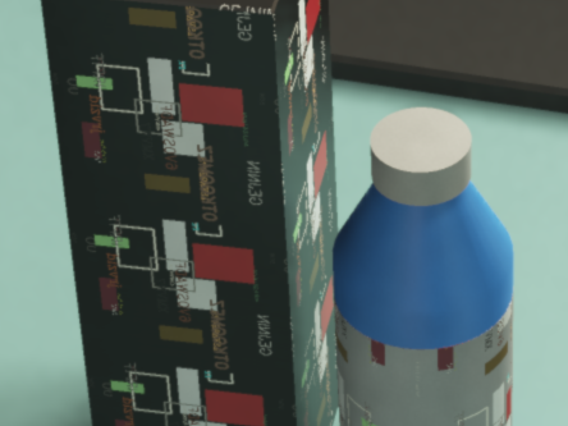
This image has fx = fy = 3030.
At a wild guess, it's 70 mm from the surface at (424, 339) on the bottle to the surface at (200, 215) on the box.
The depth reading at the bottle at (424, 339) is 908 mm.
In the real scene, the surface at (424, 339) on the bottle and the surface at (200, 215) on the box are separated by 78 mm, point to point.
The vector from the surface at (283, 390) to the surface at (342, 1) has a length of 273 mm.
